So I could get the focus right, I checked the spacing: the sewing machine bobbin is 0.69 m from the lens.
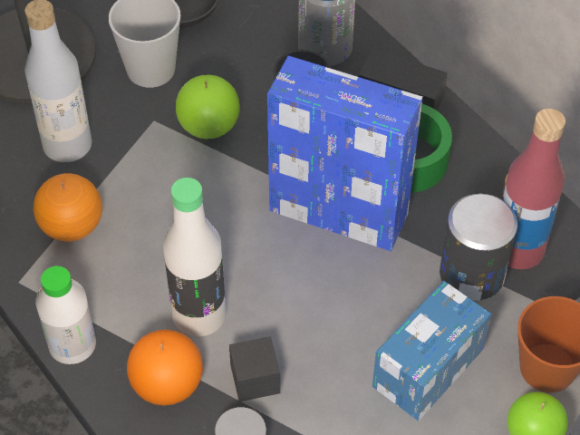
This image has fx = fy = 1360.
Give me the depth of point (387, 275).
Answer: I'd estimate 1.55 m.
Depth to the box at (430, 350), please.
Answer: Close to 1.4 m.
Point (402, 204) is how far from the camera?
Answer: Somewhere near 1.53 m.
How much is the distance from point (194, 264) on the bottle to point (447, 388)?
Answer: approx 0.31 m
